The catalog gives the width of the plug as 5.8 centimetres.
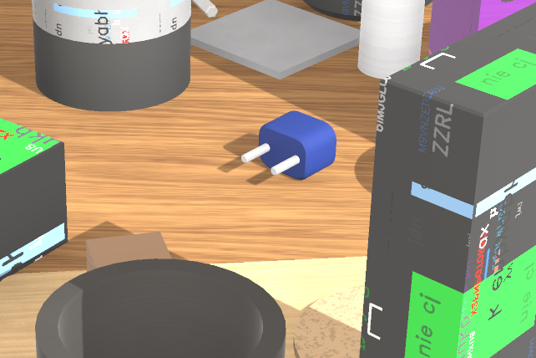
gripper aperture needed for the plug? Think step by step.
Real span = 5.8 cm (given)
So the width is 5.8 cm.
